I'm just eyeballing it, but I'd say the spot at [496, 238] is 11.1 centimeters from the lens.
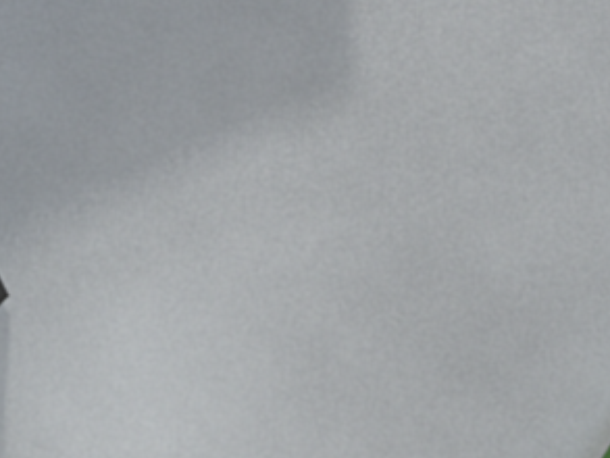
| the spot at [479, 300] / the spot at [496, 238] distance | 1.1 centimeters |
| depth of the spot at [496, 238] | 20.3 centimeters |
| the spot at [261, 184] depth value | 20.2 centimeters |
